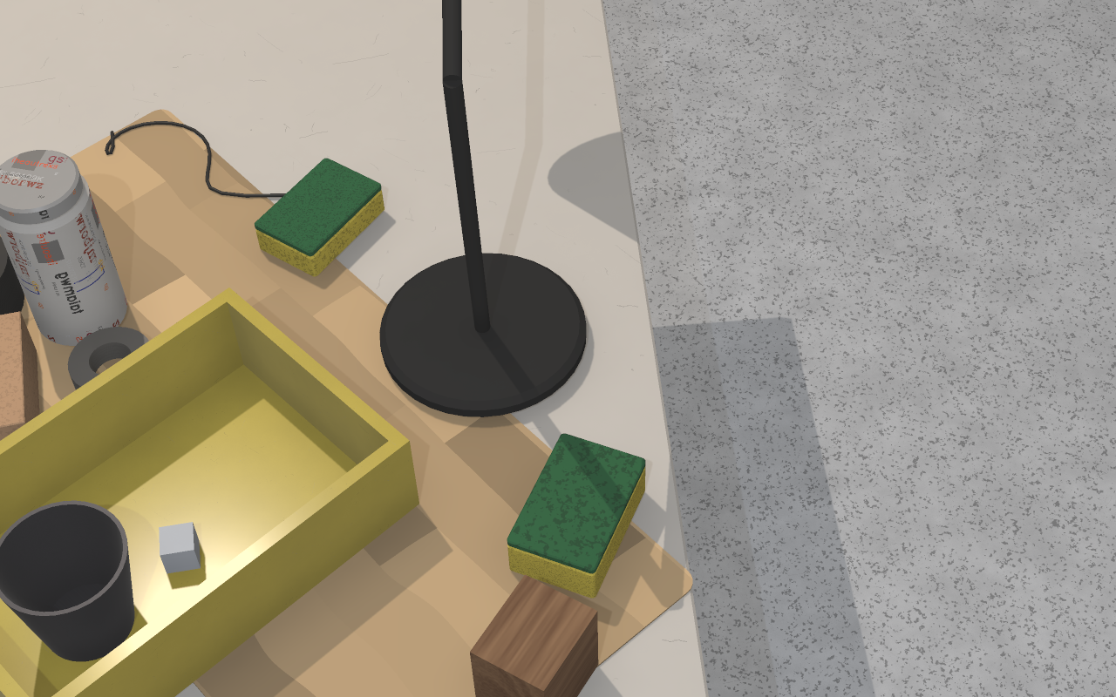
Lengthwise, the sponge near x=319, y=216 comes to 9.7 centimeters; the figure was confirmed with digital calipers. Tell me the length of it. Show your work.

True span ≈ 9.7 cm, as given
Answer: 9.7 cm
